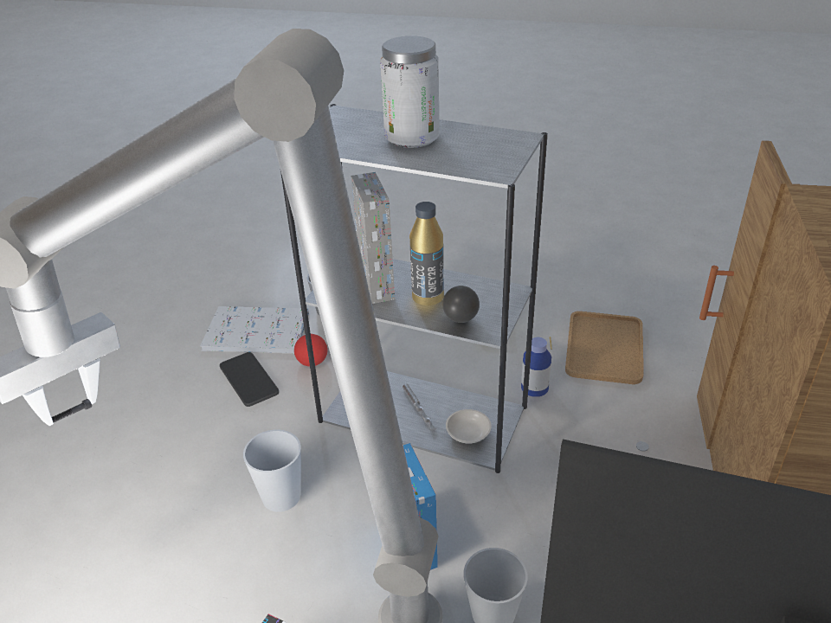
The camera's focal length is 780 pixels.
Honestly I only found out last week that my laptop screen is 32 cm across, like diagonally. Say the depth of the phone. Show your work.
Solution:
True size ≈ 6.9 cm
Edge pixels: (233, 388), (263, 369)
Size in the image = √((263 - 233)² + (388 - 369)²) = 36 px
Depth = focal length · true size / size in the image = 780 · 6.9 / 36 = 149.5 cm
